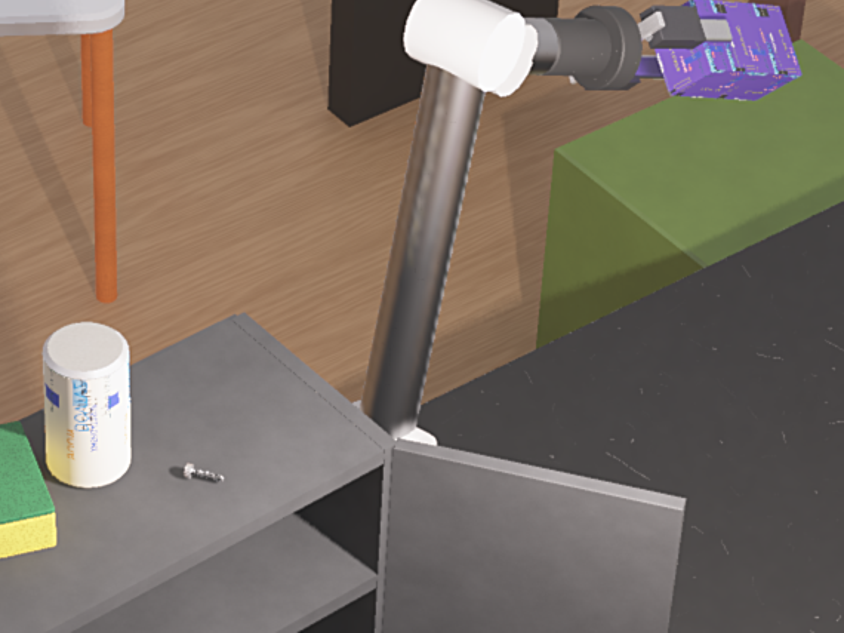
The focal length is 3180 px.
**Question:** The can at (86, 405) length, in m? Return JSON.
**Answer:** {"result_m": 0.13}

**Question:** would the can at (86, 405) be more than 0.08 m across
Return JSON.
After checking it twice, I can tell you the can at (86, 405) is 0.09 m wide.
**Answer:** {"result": true}

